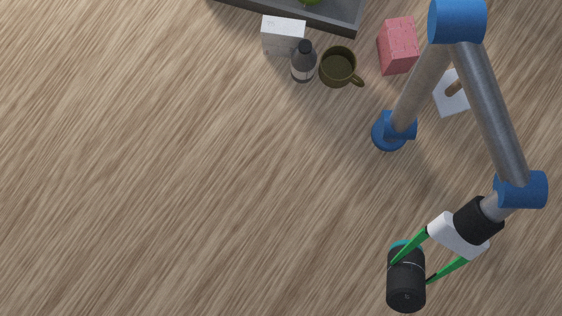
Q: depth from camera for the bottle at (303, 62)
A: 146.9 centimetres
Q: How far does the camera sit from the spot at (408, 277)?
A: 126.5 centimetres
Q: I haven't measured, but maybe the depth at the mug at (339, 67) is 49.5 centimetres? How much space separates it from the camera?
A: 163.3 centimetres
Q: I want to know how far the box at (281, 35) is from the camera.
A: 146.1 centimetres
